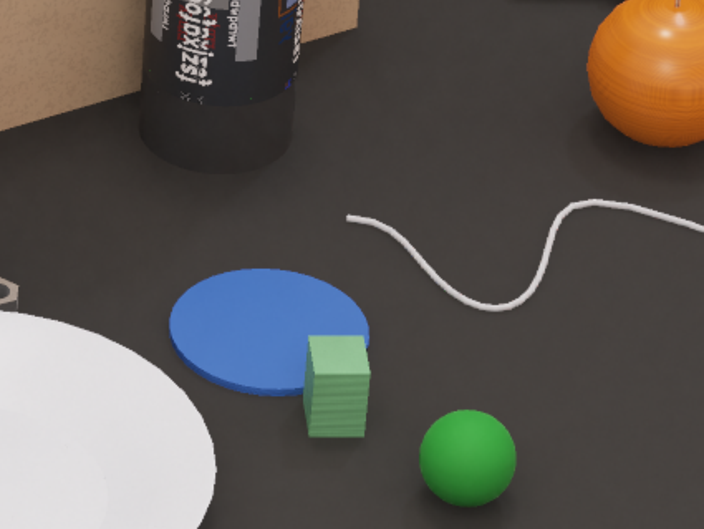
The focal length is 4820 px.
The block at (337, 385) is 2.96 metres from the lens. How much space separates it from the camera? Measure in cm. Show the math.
Distance from the camera = 296.0 cm, as given
Answer: 296.0 cm
